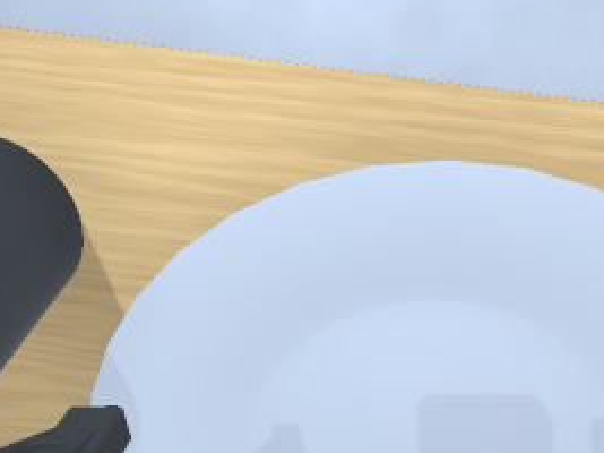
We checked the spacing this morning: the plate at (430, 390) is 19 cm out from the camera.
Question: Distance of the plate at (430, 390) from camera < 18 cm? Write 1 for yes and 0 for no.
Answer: 0

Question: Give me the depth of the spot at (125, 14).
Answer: The depth at the spot at (125, 14) is 17 cm.

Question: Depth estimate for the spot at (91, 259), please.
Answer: The depth of the spot at (91, 259) is 20 cm.

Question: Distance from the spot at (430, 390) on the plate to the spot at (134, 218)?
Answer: Between the spot at (430, 390) on the plate and the spot at (134, 218), the distance is 11 cm.

